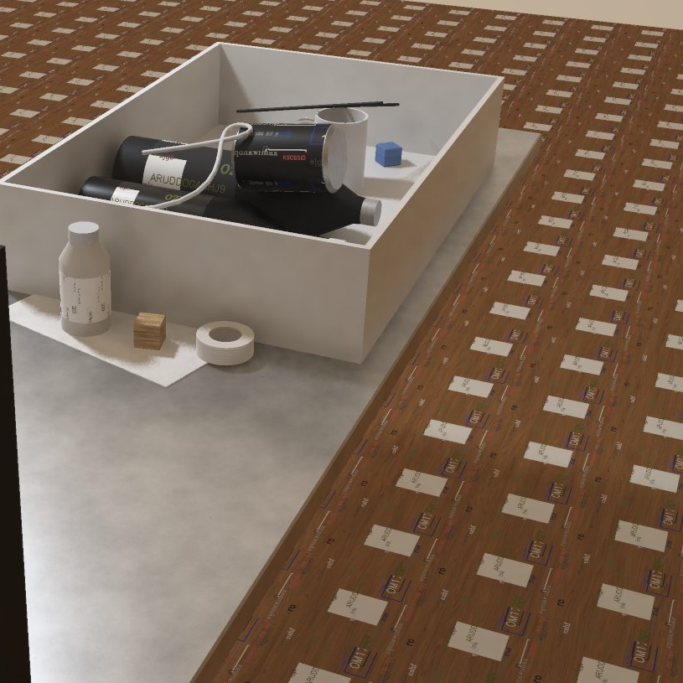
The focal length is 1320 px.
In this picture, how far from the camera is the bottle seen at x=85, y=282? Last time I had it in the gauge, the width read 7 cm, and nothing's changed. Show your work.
True span ≈ 7.0 cm (given)
Opposite edges: (60, 279), (110, 278)
Apparent span = √((110 − 60)² + (279 − 278)²) = 50 px
Distance from the camera = focal length × true span / apparent span = 1320 × 7.0 / 50 = 184.8 cm
